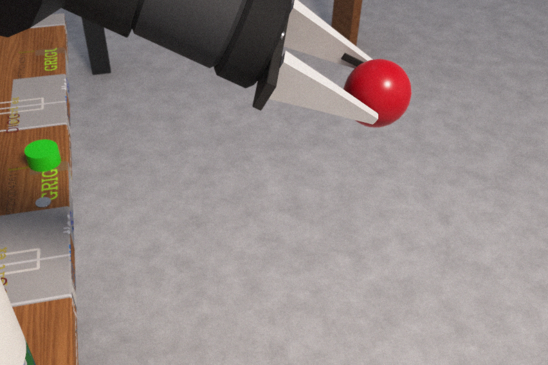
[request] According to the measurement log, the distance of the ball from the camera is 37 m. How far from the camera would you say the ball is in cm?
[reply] It looks closer to 37 centimeters, so I'd double-check that 37 m.
